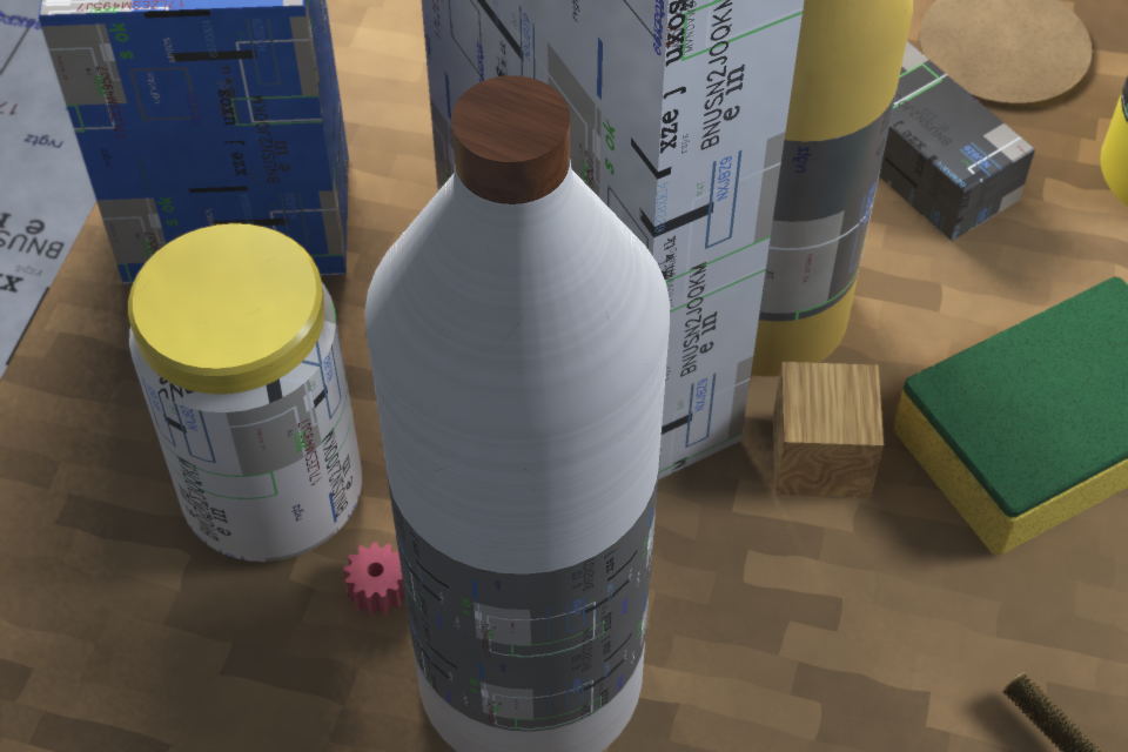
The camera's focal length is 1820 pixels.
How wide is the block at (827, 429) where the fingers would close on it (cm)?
roughly 4.5 centimeters
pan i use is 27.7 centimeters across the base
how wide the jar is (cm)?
roughly 7.3 centimeters
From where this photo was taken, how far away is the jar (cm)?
roughly 64.4 centimeters
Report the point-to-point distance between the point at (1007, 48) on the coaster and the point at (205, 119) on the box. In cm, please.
roughly 40.8 centimeters
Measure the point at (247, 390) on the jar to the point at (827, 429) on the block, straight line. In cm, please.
roughly 23.6 centimeters
